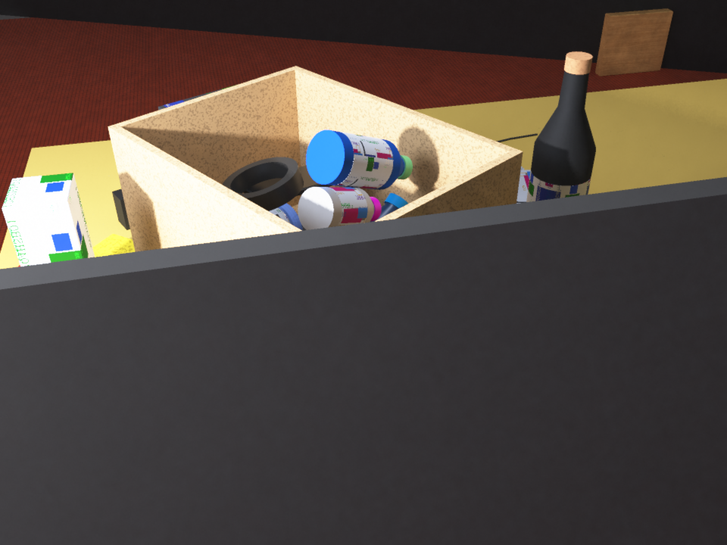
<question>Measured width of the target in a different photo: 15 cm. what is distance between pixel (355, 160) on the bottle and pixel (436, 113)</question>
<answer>70.4 cm.</answer>
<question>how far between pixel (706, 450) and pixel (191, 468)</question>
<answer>41.4 cm.</answer>
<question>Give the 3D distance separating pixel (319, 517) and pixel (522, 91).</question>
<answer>355.4 cm.</answer>
